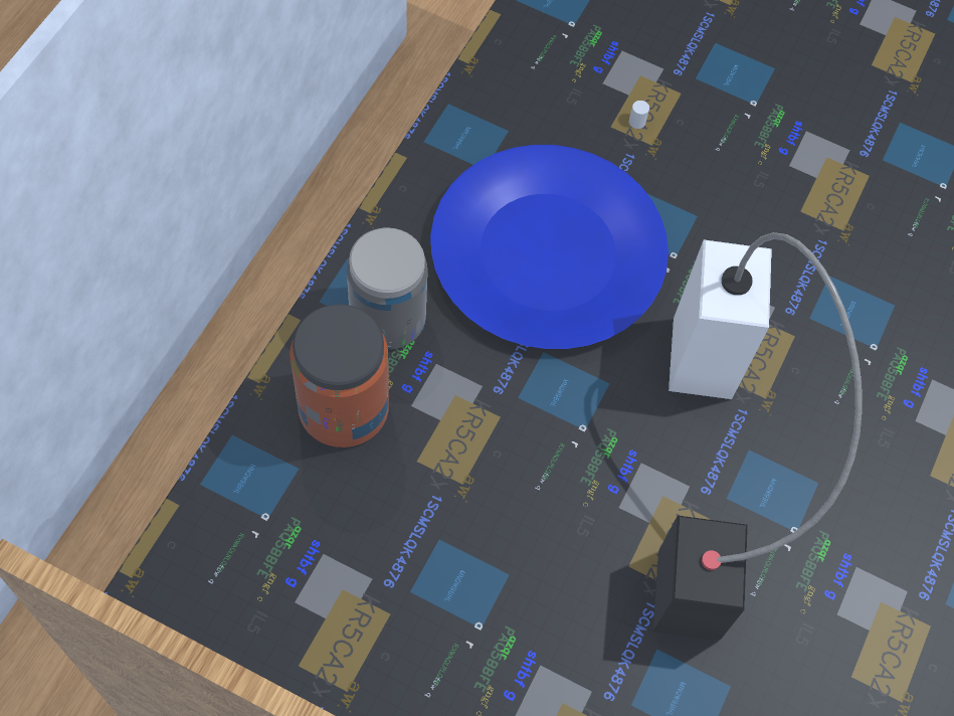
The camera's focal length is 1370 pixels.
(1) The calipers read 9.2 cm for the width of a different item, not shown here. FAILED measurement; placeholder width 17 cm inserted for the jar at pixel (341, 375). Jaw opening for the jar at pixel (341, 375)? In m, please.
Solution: 0.08 m
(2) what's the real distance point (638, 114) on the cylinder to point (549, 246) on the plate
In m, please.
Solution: 0.19 m
